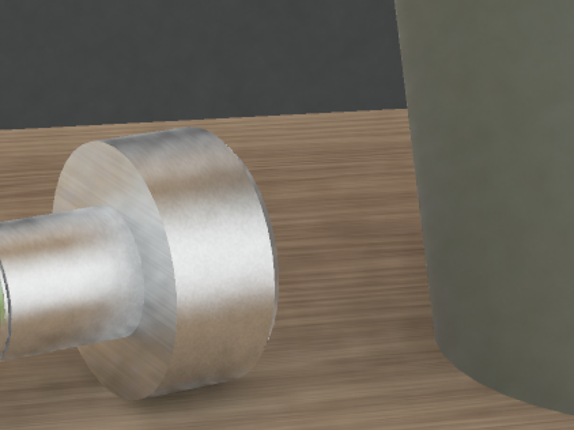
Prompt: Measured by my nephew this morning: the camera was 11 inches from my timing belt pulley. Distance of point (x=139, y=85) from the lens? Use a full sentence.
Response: Relative to the camera, point (x=139, y=85) sits at a depth of 58.4 inches.

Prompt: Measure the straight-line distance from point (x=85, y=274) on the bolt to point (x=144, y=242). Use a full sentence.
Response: Between point (x=85, y=274) on the bolt and point (x=144, y=242), the distance is 0.4 inches.

